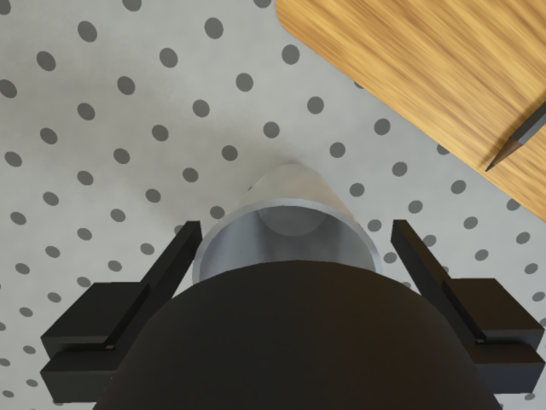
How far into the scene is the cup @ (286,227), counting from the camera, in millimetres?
213 millimetres.

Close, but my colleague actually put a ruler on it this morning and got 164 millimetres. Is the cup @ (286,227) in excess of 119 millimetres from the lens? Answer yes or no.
Yes

